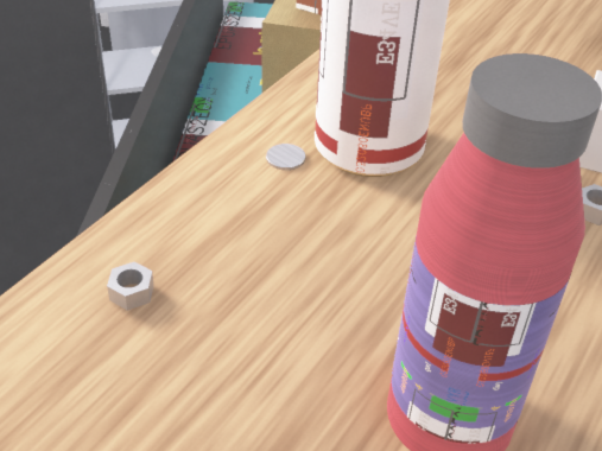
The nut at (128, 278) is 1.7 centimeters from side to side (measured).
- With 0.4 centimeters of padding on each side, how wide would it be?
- 2.5 centimeters
